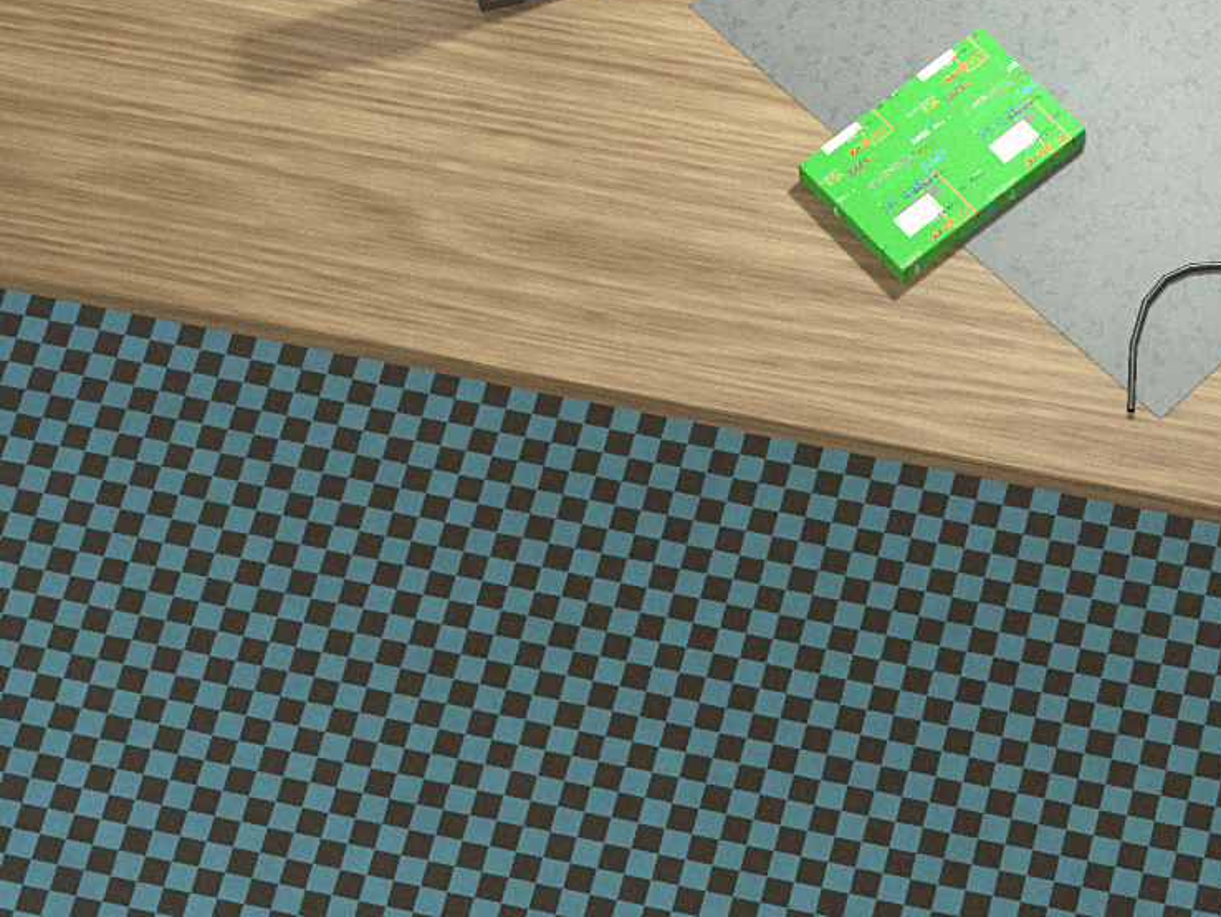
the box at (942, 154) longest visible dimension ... 0.19 metres
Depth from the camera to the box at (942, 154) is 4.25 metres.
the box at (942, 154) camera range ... 4.25 metres
